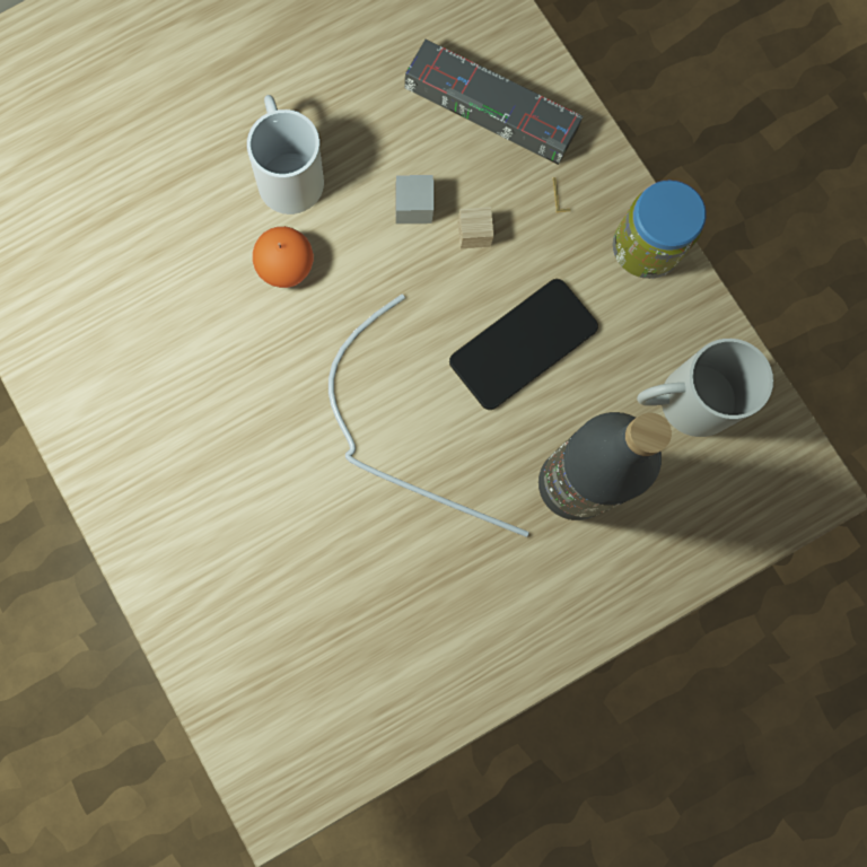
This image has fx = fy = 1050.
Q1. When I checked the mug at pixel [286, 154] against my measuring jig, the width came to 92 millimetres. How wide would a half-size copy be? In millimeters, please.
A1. 46 millimetres

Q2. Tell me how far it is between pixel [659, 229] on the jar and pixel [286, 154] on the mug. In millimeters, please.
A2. 495 millimetres

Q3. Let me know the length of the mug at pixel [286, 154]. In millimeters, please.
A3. 134 millimetres

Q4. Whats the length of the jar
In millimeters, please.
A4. 128 millimetres

